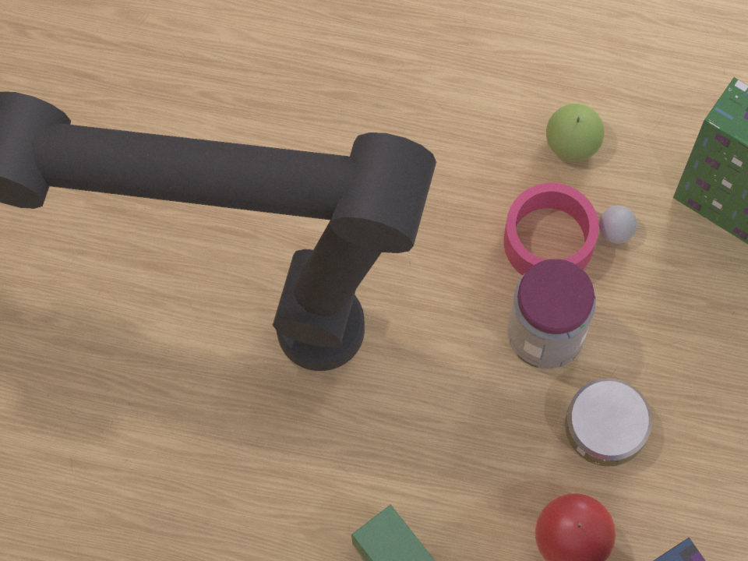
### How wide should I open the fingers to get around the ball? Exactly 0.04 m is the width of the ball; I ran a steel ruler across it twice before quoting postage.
0.04 m

